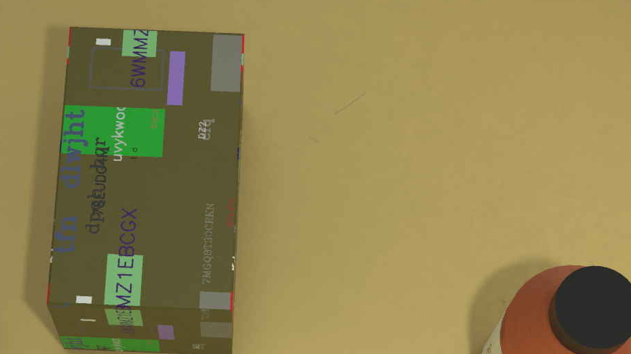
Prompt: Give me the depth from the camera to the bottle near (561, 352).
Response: Roughly 60.2 cm.

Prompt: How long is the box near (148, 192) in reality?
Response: Roughly 13.3 cm.

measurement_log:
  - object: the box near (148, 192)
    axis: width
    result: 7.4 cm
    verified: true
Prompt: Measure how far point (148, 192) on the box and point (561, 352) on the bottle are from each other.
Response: Roughly 17.7 cm.

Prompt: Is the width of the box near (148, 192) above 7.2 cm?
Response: Yes.

